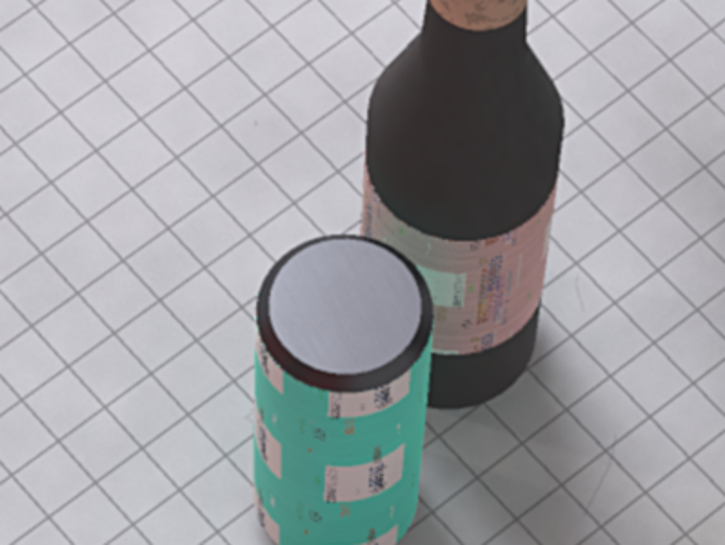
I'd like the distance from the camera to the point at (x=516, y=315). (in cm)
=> Approximately 138 centimeters.
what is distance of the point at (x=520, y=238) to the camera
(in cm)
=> Approximately 133 centimeters.
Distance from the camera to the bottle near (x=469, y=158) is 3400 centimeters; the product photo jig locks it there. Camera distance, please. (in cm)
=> About 129 centimeters, going by the photo. Is 3400 centimeters a typo?
